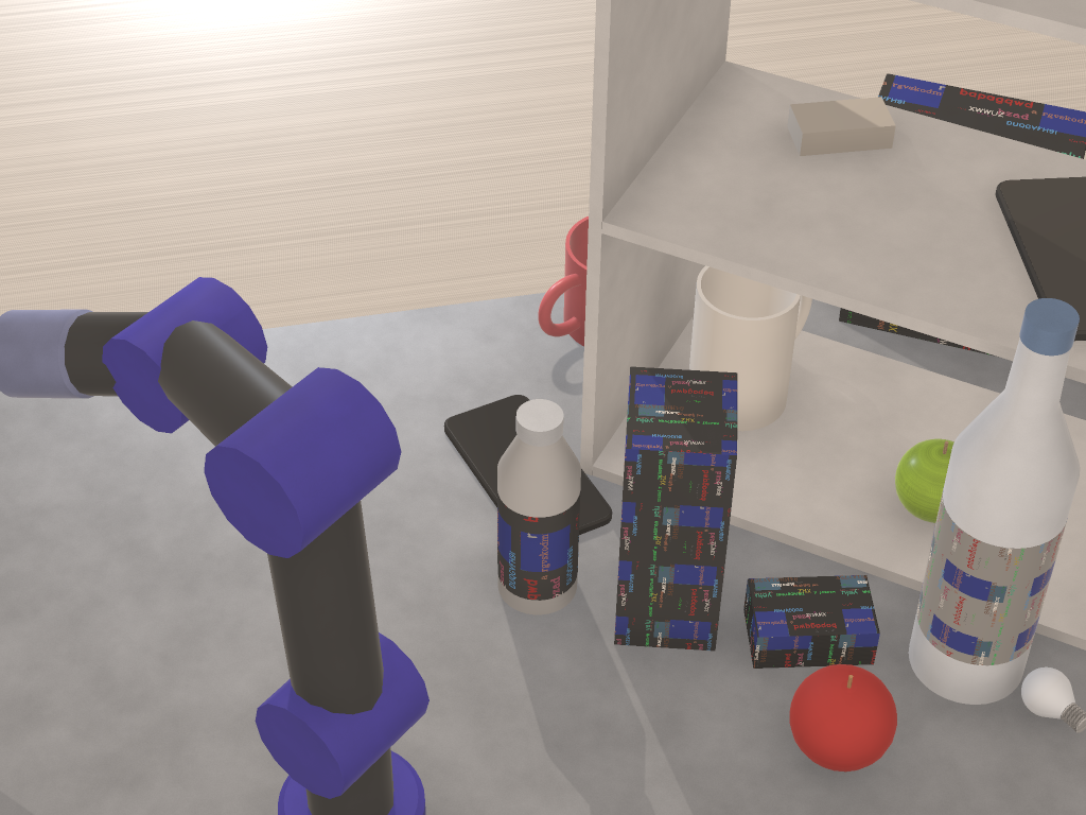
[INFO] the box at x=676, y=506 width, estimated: 0.07 m
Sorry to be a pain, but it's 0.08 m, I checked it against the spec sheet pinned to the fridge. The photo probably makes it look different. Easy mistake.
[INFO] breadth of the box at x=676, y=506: 0.08 m
